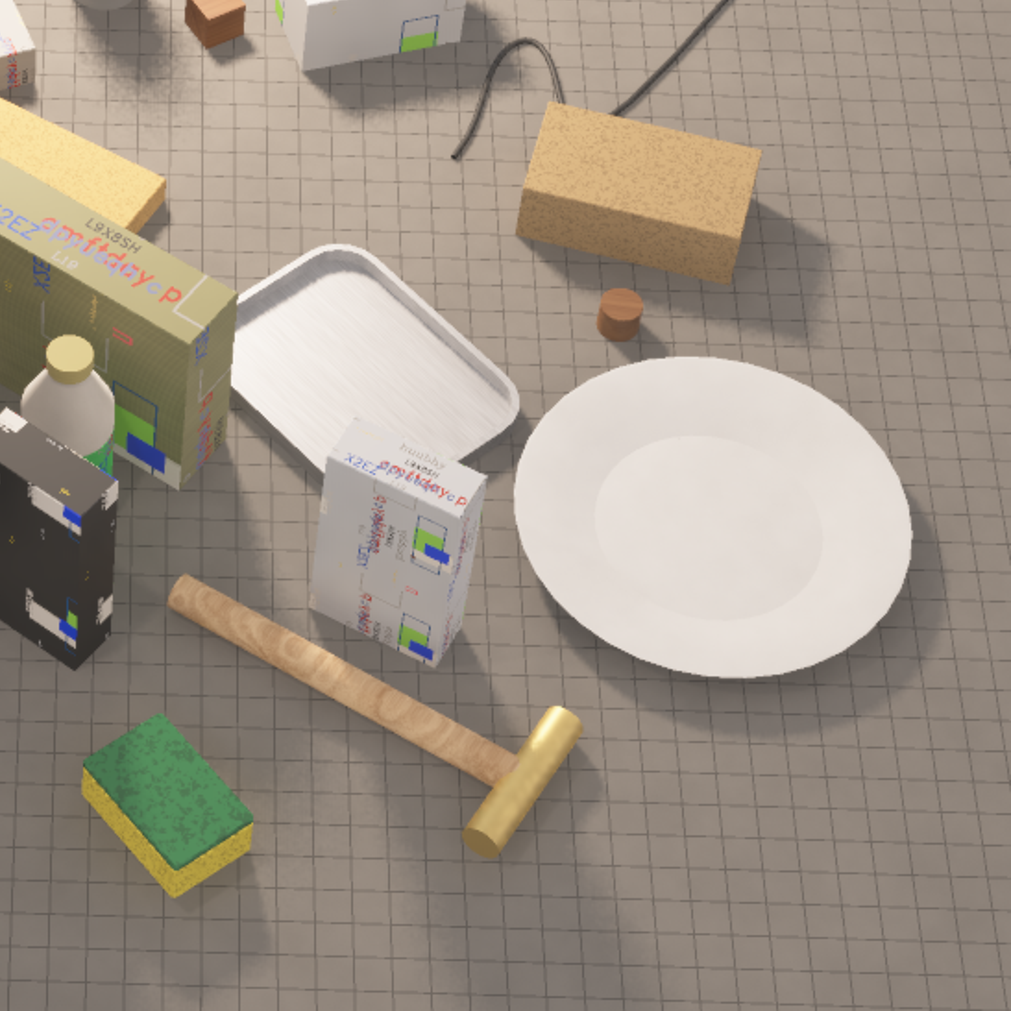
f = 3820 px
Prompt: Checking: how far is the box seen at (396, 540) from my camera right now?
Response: 242 cm

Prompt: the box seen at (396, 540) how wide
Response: 10 cm

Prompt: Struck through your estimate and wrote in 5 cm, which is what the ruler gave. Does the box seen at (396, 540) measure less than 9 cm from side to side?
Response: yep

